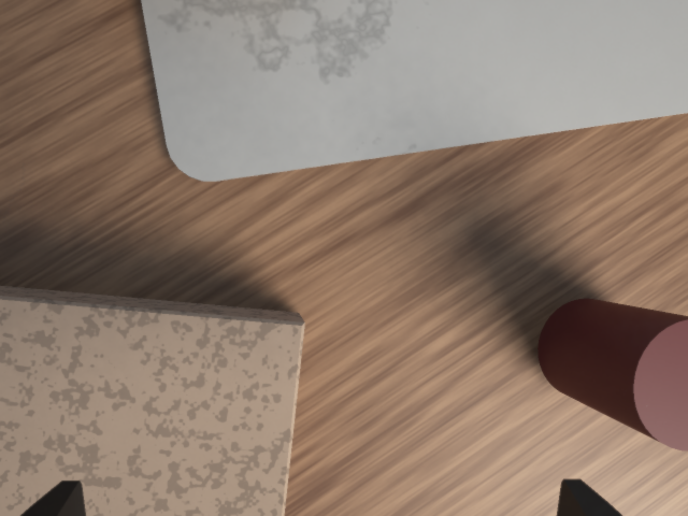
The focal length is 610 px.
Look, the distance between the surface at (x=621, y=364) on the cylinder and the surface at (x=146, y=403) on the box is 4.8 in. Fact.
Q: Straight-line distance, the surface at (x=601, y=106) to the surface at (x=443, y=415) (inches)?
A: 4.4 in.
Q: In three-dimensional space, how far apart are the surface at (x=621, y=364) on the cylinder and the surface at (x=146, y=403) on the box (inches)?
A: 4.8 in.
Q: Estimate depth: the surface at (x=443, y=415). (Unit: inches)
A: 7.6 in.
